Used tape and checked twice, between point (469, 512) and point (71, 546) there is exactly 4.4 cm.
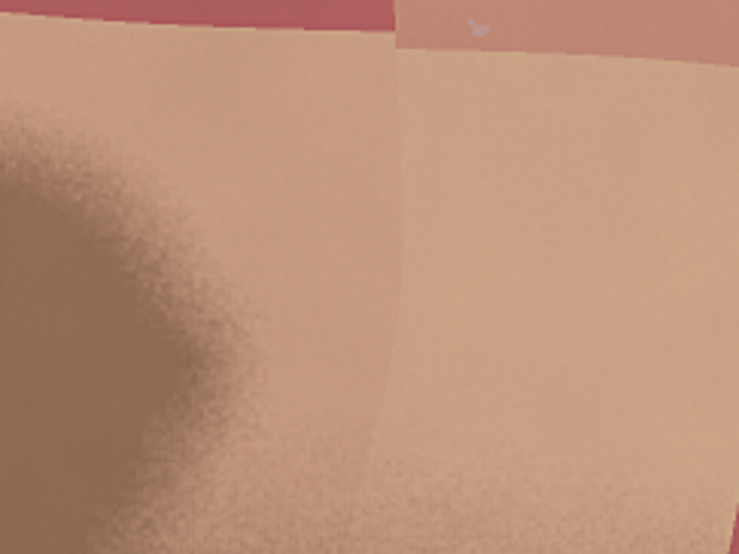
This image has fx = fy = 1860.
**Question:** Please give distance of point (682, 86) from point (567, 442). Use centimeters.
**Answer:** ~4 cm

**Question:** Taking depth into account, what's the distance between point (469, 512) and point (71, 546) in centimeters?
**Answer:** 4.4 cm

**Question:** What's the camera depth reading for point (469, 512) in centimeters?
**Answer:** ~20.5 cm

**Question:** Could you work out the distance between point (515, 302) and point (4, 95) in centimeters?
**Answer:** ~5.8 cm

